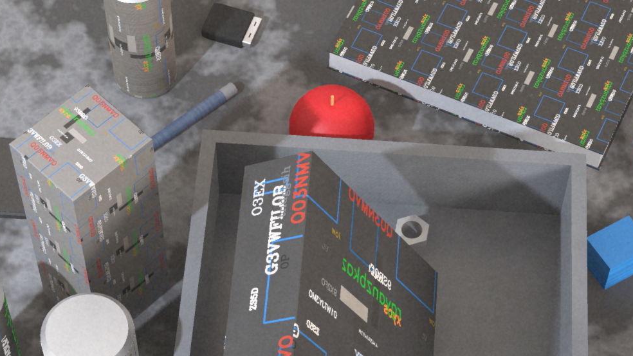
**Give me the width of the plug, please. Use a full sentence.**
In reality, the plug is 5 cm wide.

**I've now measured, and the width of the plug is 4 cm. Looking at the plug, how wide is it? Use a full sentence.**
The width across the plug works out to 4 cm.

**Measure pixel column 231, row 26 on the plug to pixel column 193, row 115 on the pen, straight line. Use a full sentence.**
The distance from pixel column 231, row 26 on the plug to pixel column 193, row 115 on the pen is 9 cm.

